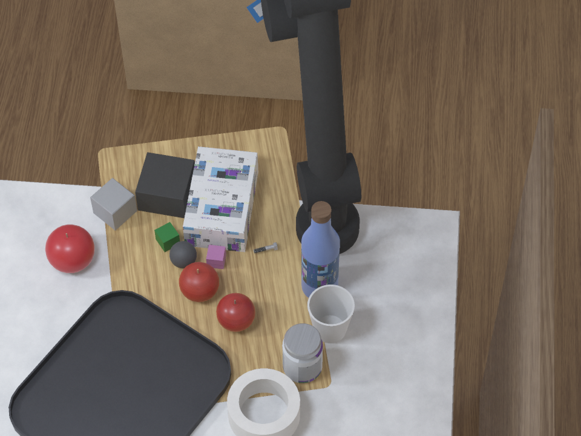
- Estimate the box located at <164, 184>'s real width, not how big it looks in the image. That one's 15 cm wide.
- According to the information above, 15 cm.
